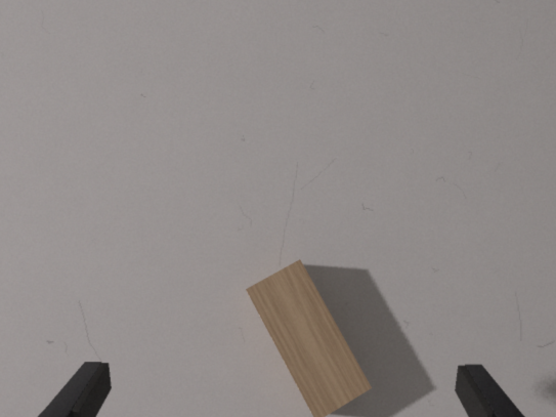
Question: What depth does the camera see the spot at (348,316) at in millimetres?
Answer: Around 276 millimeters.

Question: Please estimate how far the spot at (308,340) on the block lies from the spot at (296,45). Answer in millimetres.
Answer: Around 181 millimeters.

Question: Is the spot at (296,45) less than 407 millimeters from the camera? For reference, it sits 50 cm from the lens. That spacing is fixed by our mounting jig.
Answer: No.

